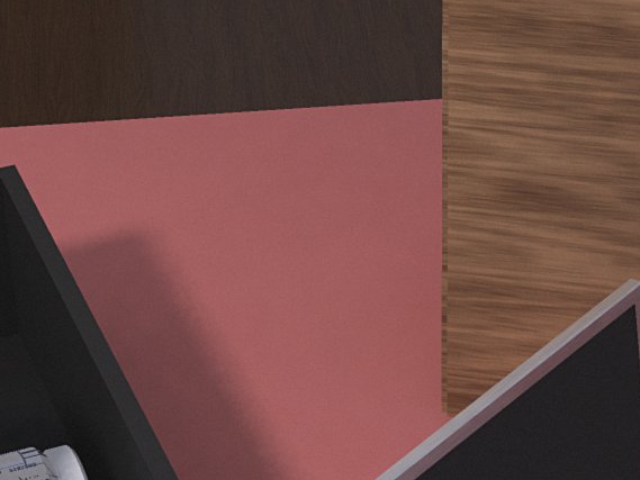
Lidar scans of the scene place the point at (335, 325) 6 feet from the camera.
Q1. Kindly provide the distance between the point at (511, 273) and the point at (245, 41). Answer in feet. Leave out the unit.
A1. 8.1

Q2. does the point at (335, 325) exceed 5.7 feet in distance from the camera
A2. yep

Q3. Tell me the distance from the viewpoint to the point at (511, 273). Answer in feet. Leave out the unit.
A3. 5.4

